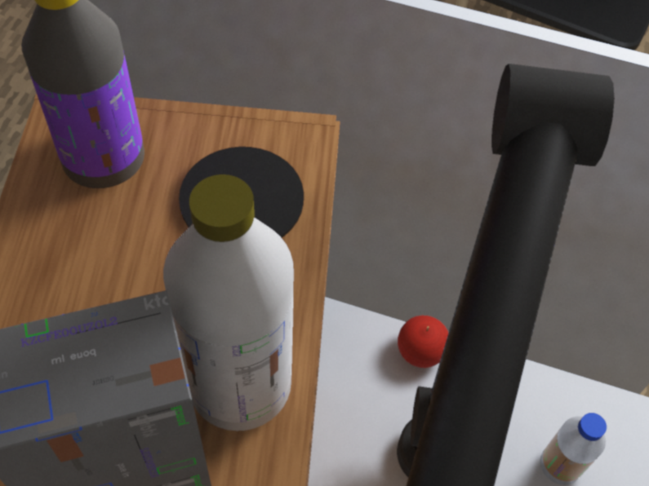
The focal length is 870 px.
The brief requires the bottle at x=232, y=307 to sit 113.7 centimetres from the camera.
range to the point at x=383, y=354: 119.5 centimetres
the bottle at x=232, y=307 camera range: 43.3 centimetres
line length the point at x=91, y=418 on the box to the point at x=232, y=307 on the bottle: 8.7 centimetres
